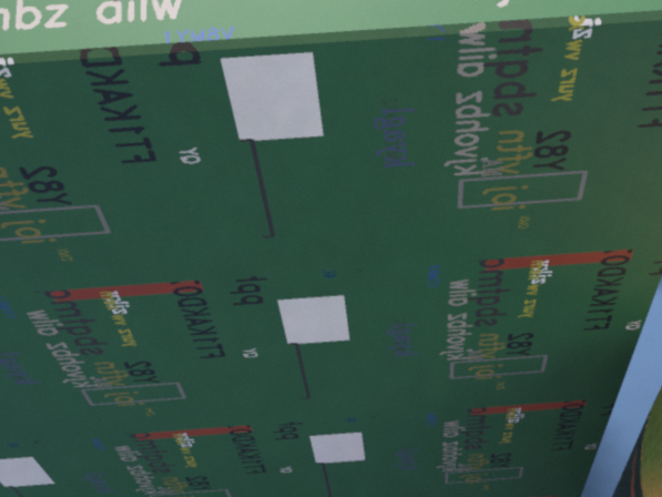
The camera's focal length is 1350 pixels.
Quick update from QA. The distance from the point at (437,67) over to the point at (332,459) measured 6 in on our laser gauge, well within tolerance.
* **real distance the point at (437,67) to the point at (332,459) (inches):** 6
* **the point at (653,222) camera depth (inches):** 8
